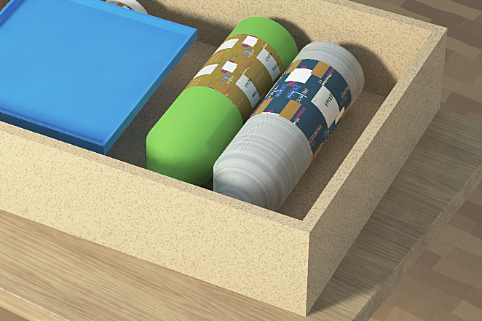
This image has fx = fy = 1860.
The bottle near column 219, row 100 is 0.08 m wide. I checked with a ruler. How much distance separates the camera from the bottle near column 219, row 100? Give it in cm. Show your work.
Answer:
Physical size ≈ 8.0 cm, as given
Opposite edges: (191, 81), (247, 120)
Size in pixels = √((247 - 191)² + (120 - 81)²) = 68 px
Depth = focal length · physical size / size in pixels = 1860 · 8.0 / 68 = 218.8 cm
